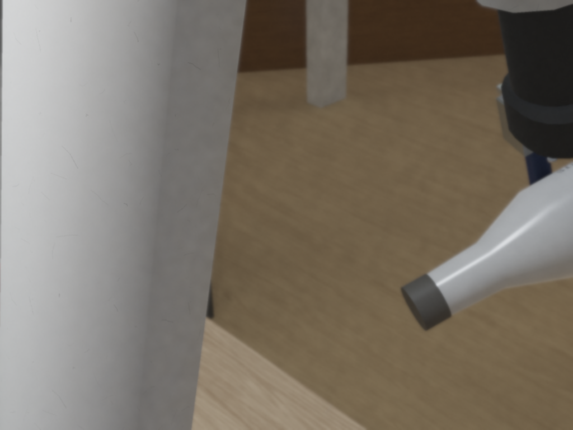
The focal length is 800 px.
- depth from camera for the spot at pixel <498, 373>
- 204.1 centimeters
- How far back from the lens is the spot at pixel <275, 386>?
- 66.3 centimeters
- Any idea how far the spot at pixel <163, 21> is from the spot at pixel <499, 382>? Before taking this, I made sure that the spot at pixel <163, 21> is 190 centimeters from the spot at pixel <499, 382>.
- 190 centimeters
